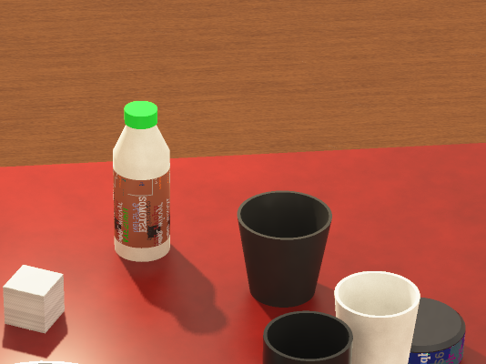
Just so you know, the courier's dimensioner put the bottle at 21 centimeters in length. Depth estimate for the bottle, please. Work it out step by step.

Physical size = 21.0 cm (from the question)
Edges: (141, 101), (141, 261)
Size in pixels = 261 - 101 = 160 px
Focal length ~ 2270 px
Distance from the camera = focal length * physical size / size in pixels = 2270 * 21.0 / 160 = 297.9 cm
